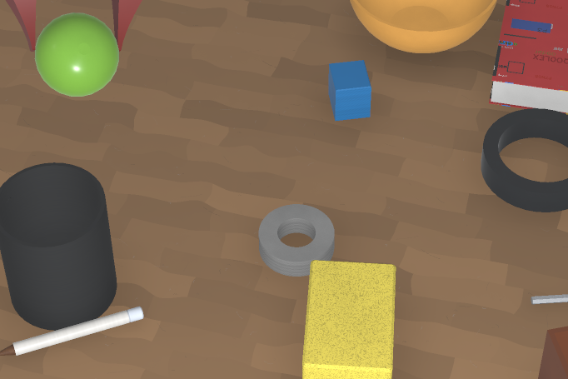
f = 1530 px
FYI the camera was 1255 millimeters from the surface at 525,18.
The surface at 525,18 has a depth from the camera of 1255 millimeters.
